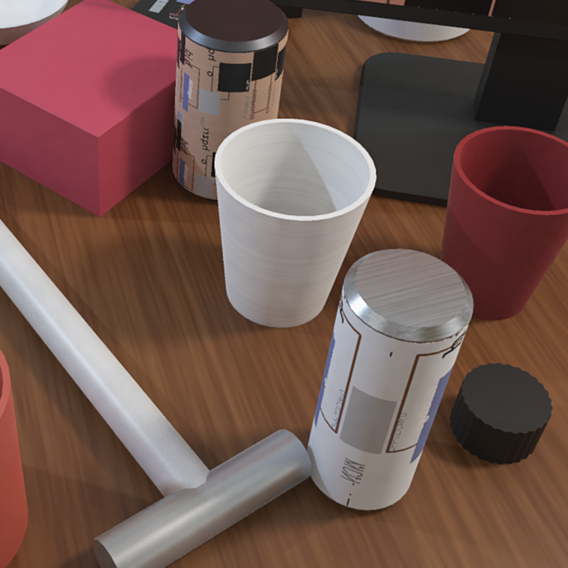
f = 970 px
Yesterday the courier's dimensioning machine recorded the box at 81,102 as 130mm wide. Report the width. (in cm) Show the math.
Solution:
Physical size = 13.0 cm (as stated)
No estimate is needed, so the answer is 13.0 cm.
